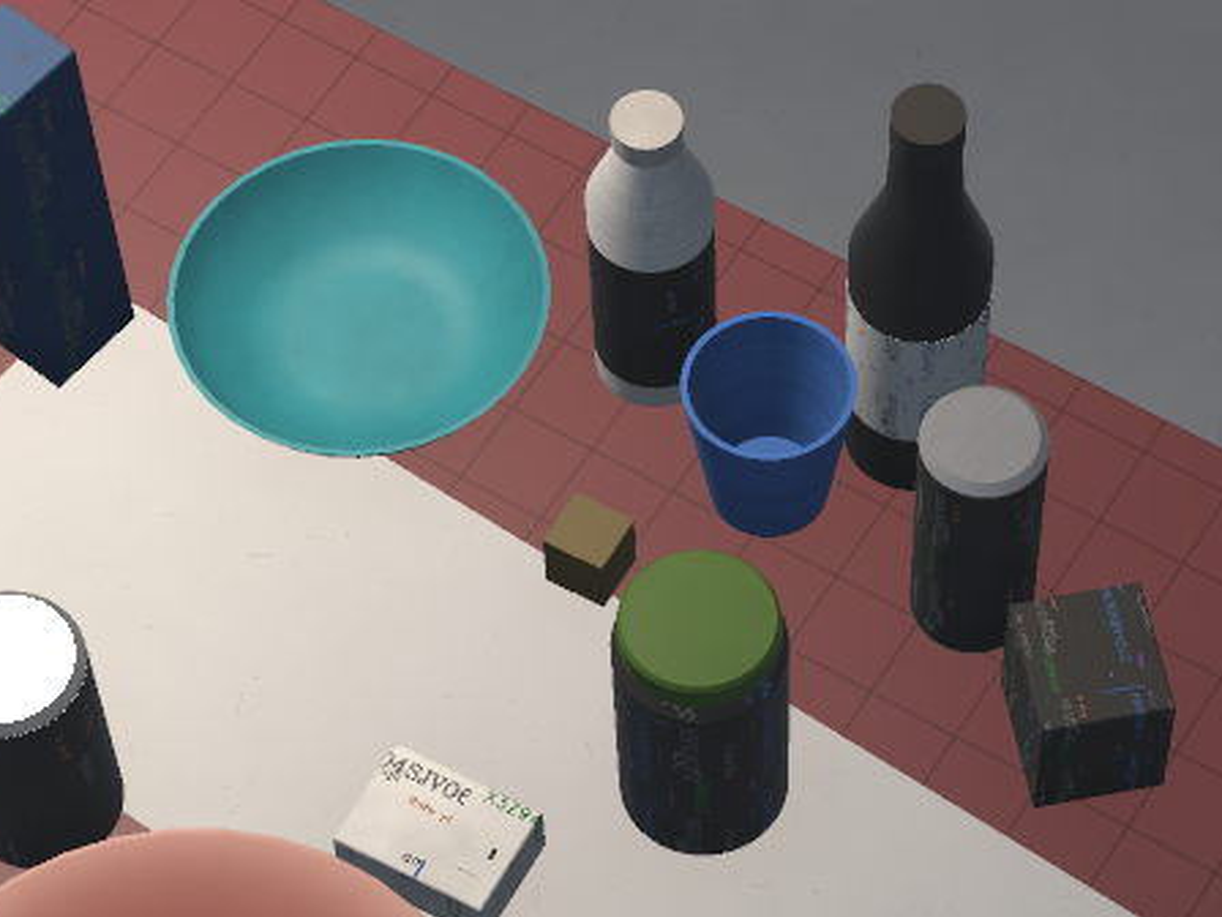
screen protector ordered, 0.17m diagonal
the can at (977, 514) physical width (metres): 0.05
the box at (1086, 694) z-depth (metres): 1.77
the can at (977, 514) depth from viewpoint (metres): 1.75
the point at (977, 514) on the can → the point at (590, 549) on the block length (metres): 0.18
